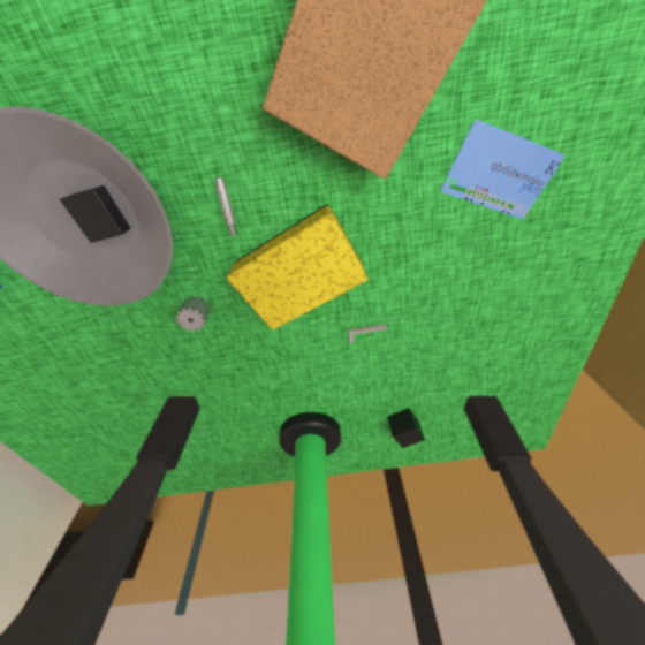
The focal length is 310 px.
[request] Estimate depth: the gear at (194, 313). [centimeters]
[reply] 29.9cm, roughly.
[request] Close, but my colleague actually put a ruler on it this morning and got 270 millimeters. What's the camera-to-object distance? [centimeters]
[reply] It's 27cm.
